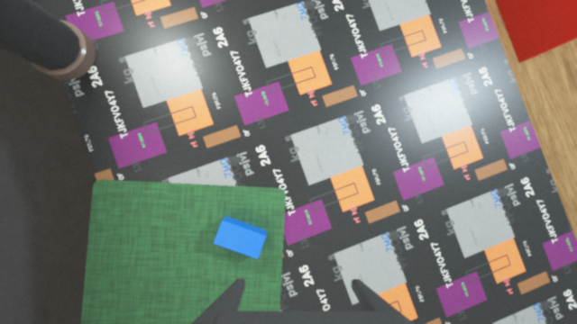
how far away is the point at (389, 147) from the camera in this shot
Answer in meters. 0.425 meters
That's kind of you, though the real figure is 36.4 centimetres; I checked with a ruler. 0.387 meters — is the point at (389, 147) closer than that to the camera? yes
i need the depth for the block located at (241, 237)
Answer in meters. 0.315 meters
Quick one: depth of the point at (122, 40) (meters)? 0.345 meters
